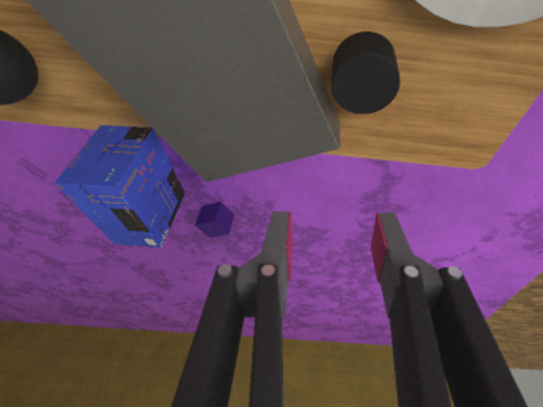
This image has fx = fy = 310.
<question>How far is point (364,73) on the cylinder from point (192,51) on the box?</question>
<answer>11.4cm</answer>
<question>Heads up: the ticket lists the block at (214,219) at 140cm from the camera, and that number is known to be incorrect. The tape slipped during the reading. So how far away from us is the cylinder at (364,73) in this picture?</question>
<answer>19.5cm</answer>
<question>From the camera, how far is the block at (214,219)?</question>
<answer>38.4cm</answer>
